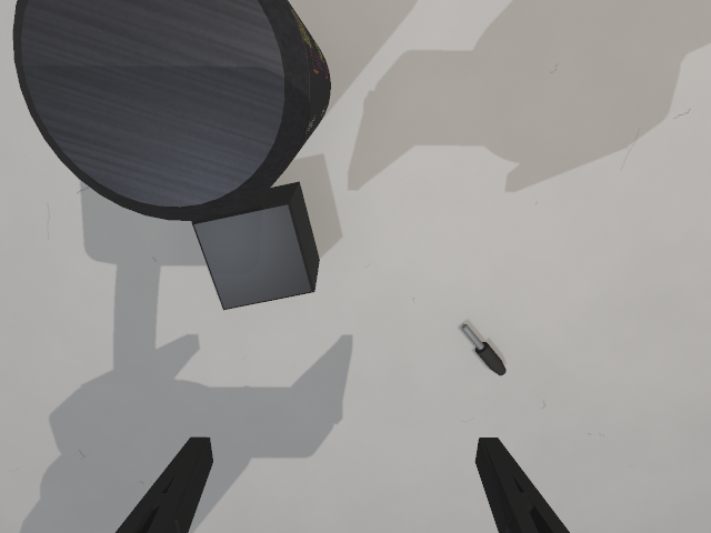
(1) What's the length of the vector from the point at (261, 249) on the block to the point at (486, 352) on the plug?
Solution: around 14 cm
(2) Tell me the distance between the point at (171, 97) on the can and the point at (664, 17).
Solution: around 22 cm
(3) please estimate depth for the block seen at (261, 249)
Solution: around 18.7 cm
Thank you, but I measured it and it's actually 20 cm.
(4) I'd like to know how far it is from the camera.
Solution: 20 cm
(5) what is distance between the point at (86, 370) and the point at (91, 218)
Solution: around 10.1 cm
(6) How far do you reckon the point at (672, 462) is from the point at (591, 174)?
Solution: around 22.6 cm
